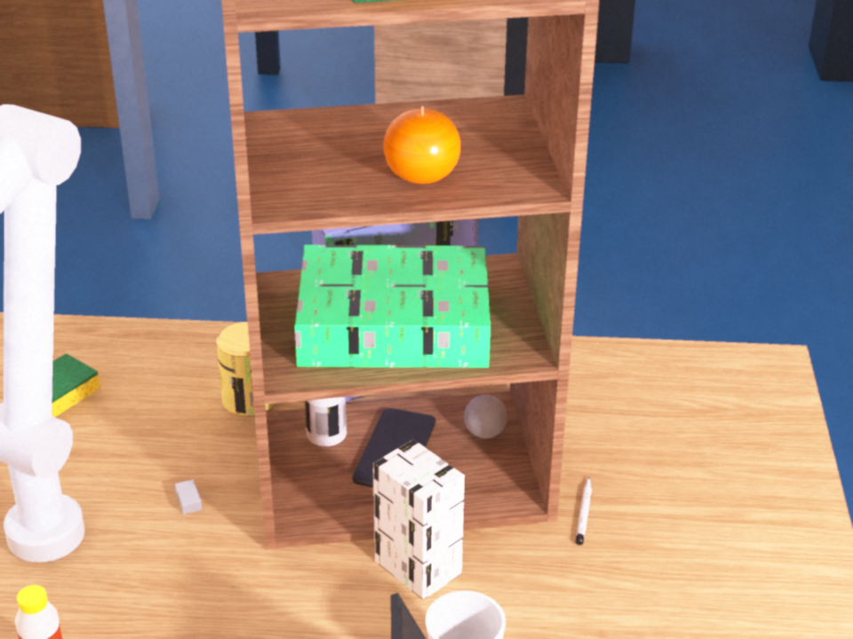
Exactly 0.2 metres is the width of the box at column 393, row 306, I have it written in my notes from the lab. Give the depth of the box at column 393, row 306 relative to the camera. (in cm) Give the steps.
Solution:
Physical size ≈ 20.0 cm (your figure)
Edge pixels: (298, 305), (488, 307)
Apparent size = √((488 - 298)² + (307 - 305)²) = 190 px
Focal length ≈ 1470 px
Distance from the camera = focal length · physical size / apparent size = 1470 · 20.0 / 190 = 154.7 cm
